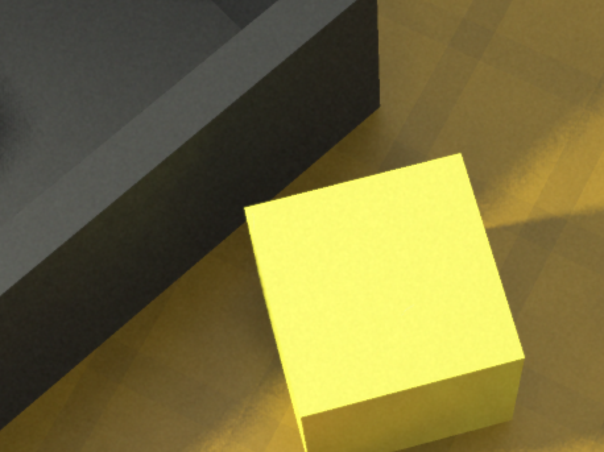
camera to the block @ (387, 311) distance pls It's 469 mm away.
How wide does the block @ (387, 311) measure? It measures about 58 mm.
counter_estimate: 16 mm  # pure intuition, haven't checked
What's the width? That'd be about 58 mm.
